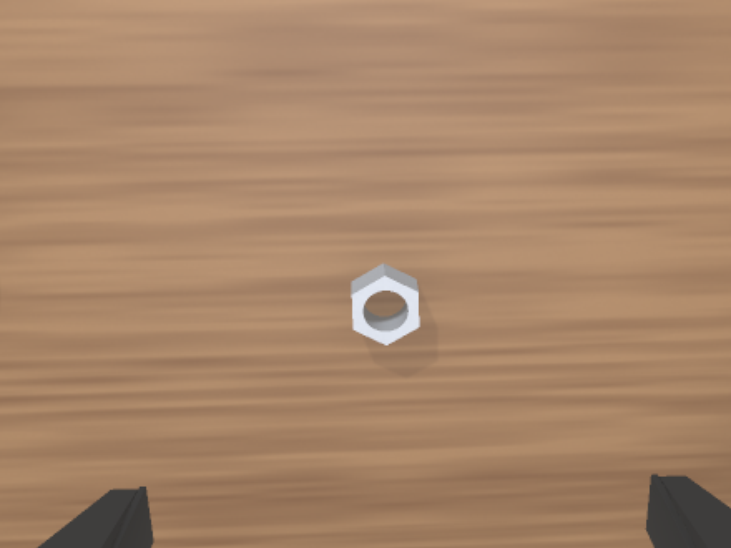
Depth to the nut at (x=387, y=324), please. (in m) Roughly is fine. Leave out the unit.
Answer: 0.17
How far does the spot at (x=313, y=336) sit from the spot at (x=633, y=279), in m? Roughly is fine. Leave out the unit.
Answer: 0.07
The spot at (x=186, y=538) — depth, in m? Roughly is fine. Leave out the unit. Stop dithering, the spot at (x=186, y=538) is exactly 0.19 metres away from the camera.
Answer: 0.19
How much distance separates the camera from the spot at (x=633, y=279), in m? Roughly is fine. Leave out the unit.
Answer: 0.17
